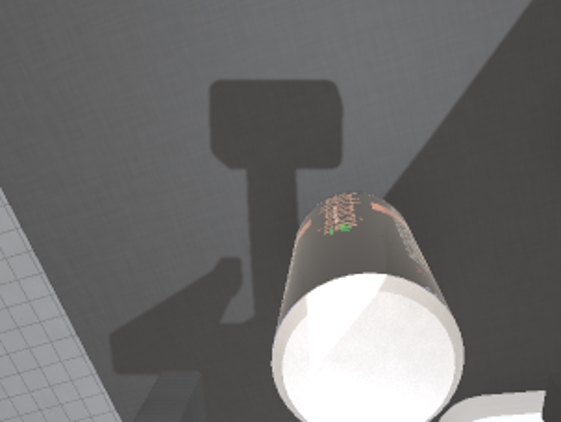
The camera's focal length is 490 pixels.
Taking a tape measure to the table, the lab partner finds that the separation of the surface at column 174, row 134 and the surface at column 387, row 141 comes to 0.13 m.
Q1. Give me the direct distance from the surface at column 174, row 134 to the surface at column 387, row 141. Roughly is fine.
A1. I get 0.13 m.

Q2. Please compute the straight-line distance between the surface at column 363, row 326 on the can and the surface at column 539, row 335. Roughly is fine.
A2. 0.21 m

